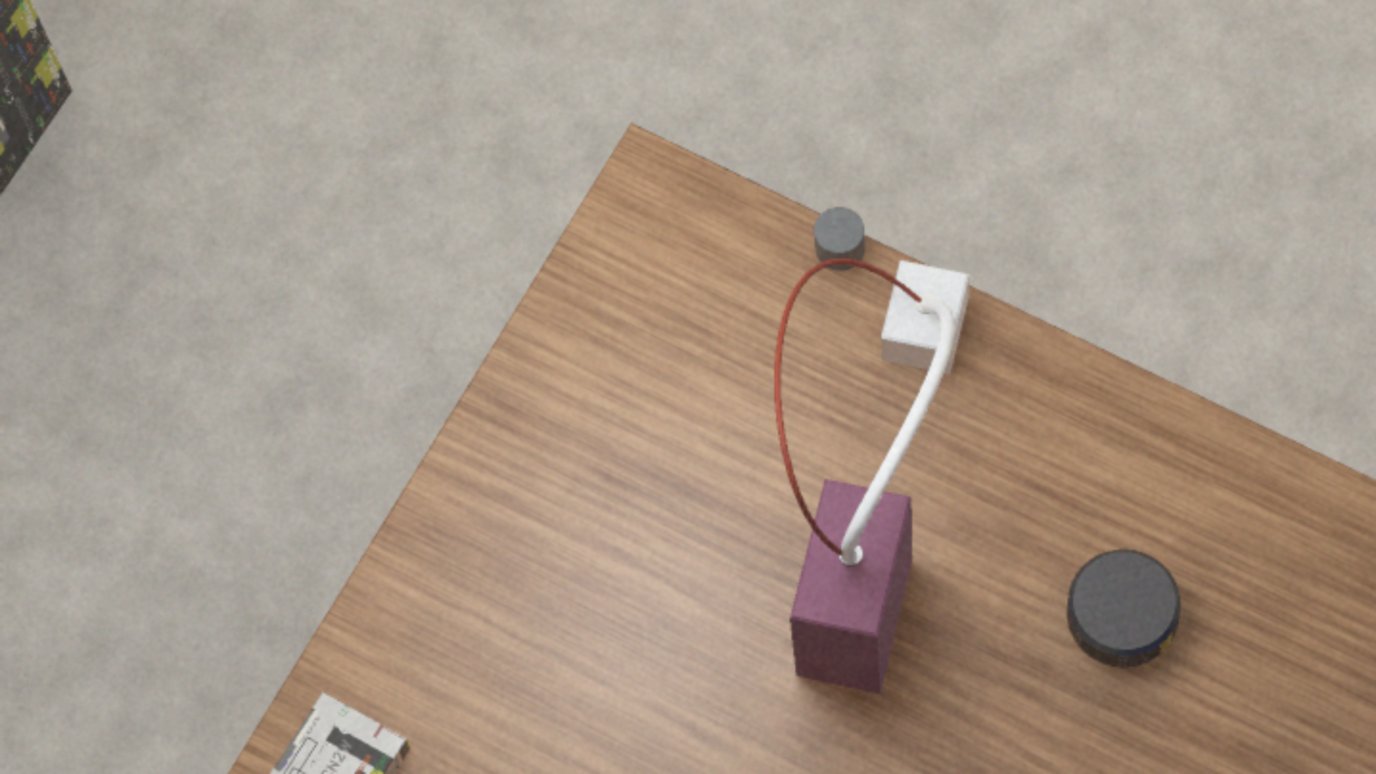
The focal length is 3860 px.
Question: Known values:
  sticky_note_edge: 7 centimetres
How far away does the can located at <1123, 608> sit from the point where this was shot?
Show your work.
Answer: Actual size ≈ 8.3 cm
Edges: (1068, 608), (1179, 608)
Apparent size = 1179 − 1068 = 111 px
Distance = focal length × actual size / apparent size = 3860 × 8.3 / 111 = 288.6 cm
